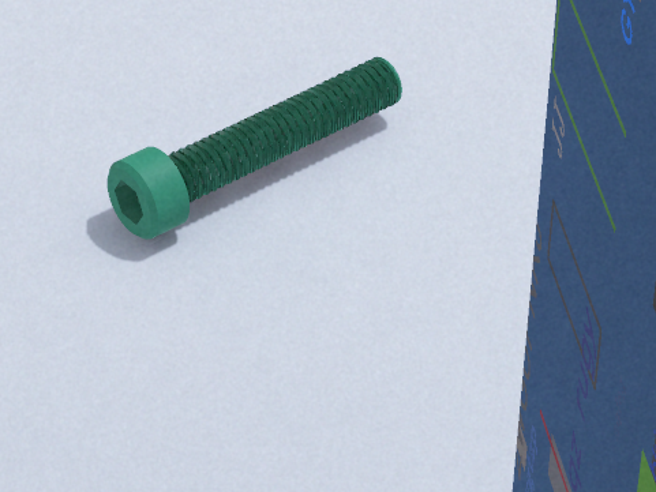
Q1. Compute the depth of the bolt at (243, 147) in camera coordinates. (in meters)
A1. Around 0.353 m.

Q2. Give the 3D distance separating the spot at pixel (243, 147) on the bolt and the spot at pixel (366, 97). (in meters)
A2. About 0.017 m.

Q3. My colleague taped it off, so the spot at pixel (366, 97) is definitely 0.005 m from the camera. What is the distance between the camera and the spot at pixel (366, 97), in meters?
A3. That 0.005 m doesn't fit this picture. I'd estimate 0.362 m.

